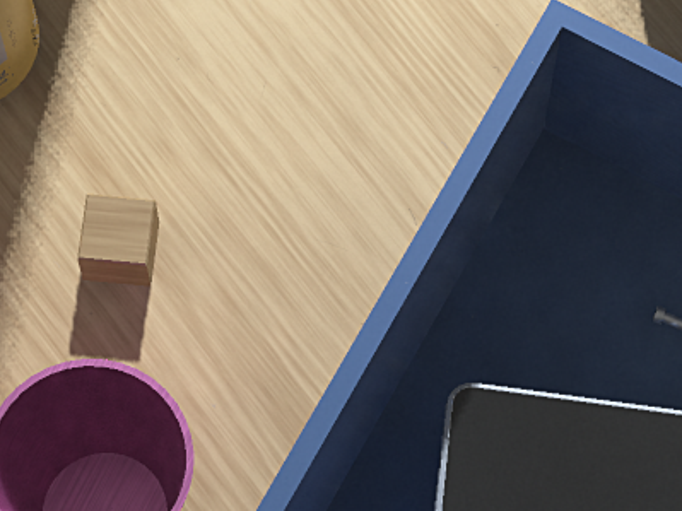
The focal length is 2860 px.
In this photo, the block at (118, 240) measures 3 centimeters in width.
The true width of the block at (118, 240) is 3 centimeters.
